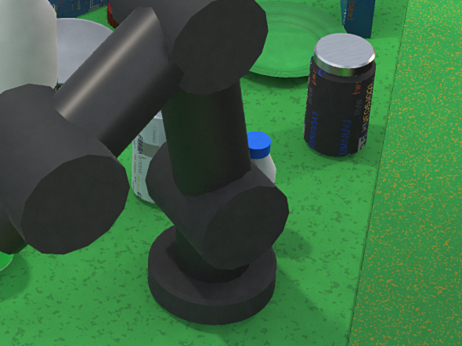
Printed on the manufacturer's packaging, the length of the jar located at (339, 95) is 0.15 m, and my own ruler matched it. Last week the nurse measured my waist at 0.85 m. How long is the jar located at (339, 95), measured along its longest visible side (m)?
0.15 m
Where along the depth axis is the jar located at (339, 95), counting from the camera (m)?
1.82 m
